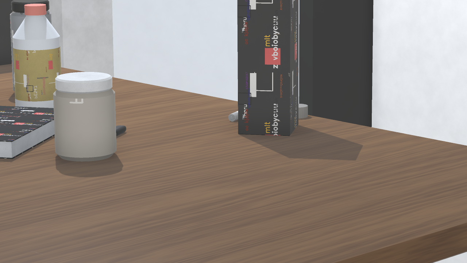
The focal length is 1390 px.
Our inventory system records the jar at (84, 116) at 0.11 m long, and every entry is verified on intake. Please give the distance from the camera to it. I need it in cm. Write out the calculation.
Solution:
Physical span ~ 11.0 cm (given)
Edges: (83, 72), (85, 161)
Apparent span = sqrt((85 - 83)**2 + (161 - 72)**2) = 89 px
Depth = focal length * physical span / apparent span = 1390 * 11.0 / 89 = 171.8 cm
